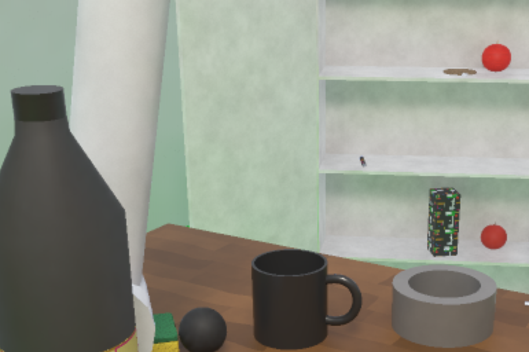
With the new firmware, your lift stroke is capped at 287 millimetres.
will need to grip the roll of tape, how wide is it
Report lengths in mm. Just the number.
105
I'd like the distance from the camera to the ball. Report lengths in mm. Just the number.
854
